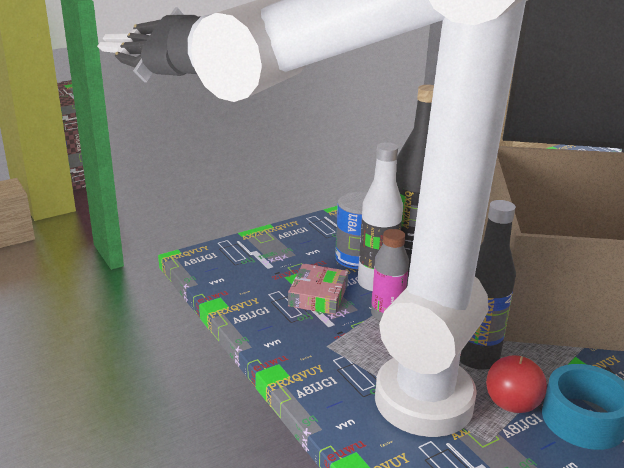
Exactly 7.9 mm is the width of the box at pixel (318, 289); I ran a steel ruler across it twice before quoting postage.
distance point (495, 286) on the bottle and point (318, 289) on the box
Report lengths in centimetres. 28.1 centimetres.
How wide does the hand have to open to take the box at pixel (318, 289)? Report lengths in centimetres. Roughly 7.9 centimetres. The 7.9 mm figure must have the wrong number or unit.
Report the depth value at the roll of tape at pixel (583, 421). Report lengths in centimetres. 84.9 centimetres.
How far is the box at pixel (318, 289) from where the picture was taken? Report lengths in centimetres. 110.8 centimetres.
